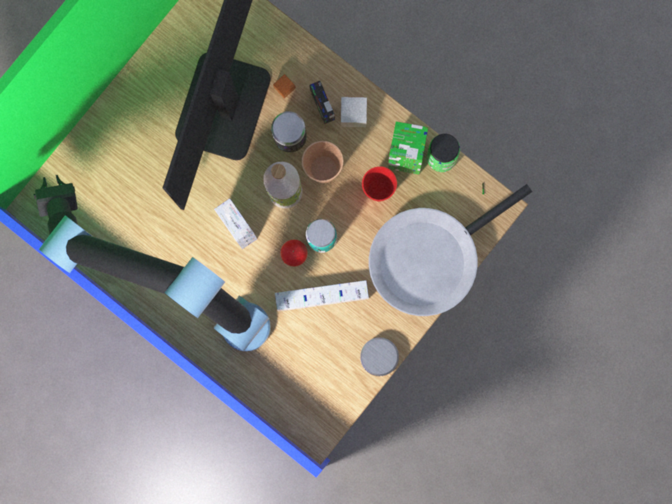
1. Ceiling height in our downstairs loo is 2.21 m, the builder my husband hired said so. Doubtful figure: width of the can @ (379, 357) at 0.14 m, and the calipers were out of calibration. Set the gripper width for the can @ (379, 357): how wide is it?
0.08 m
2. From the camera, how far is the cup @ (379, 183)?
3.59 m
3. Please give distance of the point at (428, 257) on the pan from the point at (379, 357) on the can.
0.25 m
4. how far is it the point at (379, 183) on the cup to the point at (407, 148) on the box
0.21 m
